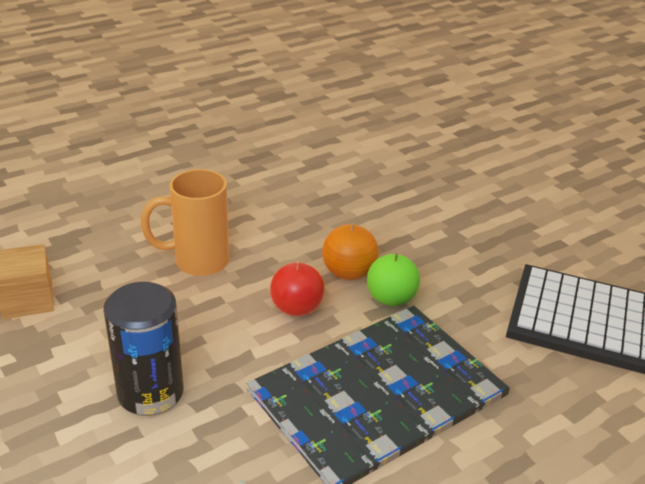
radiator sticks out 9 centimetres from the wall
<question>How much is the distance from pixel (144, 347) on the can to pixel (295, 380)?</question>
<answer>16.8 centimetres.</answer>
